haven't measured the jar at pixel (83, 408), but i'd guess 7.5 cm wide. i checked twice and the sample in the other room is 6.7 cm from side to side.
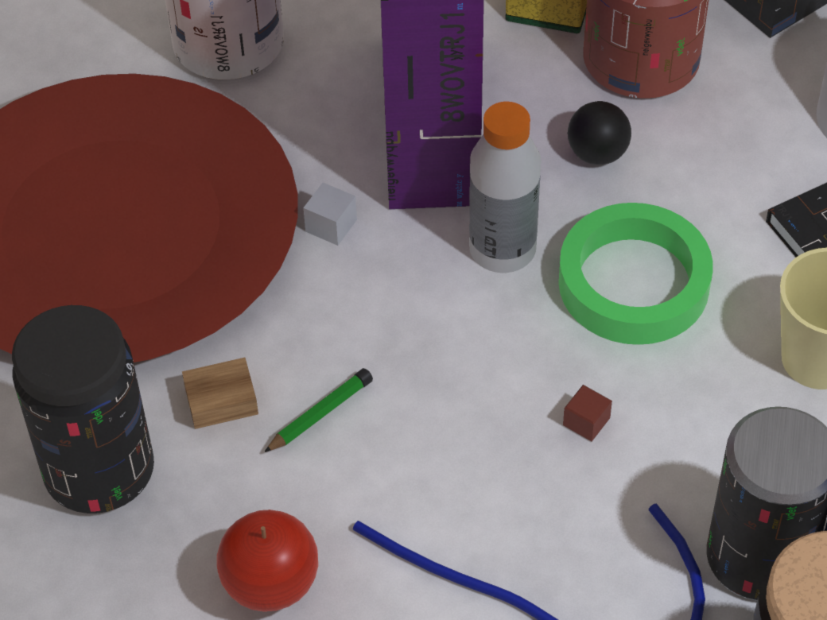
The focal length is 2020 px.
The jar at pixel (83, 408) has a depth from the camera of 117.2 cm.
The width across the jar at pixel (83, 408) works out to 6.9 cm.
